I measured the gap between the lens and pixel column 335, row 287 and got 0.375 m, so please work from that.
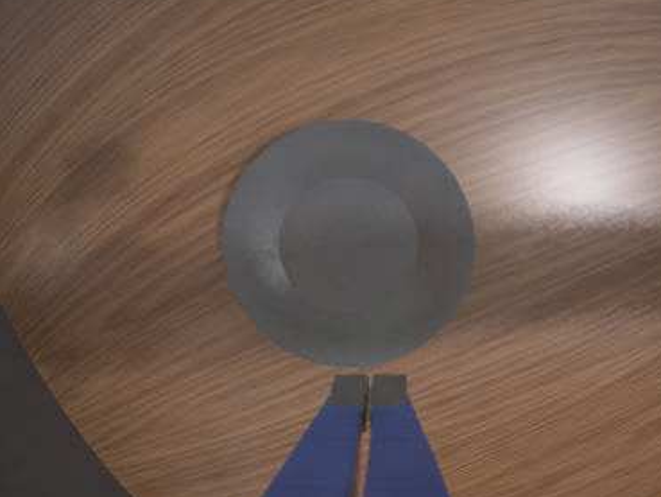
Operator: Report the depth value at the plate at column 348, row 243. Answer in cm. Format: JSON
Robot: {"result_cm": 36.5}
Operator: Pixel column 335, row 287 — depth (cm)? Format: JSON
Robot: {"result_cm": 37.5}
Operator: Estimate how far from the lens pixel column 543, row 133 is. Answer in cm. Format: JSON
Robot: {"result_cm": 32.6}
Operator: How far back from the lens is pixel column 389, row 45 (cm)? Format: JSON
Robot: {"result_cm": 32.9}
